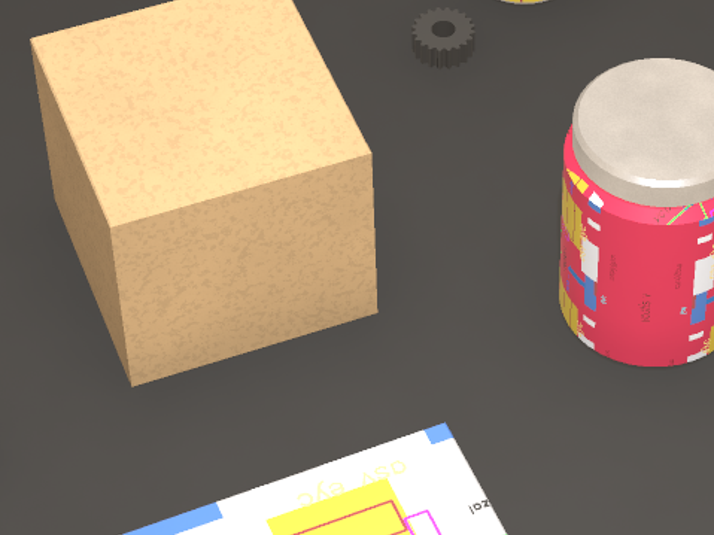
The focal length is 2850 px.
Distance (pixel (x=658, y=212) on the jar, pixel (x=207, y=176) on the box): 0.18 m
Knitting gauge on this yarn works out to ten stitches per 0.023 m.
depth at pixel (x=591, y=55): 1.3 m
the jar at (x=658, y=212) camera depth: 1.11 m
